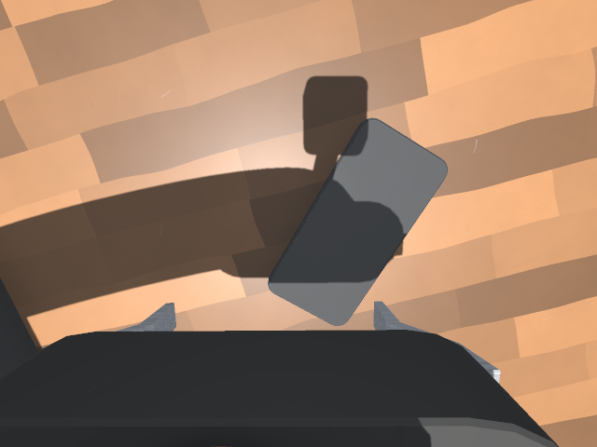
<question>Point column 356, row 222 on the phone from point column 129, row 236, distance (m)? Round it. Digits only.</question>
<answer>0.17</answer>
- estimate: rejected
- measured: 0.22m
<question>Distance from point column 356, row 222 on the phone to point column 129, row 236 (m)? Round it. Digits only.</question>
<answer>0.22</answer>
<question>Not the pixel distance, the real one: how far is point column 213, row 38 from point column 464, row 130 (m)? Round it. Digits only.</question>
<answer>0.23</answer>
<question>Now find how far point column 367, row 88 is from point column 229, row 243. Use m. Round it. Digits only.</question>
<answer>0.19</answer>
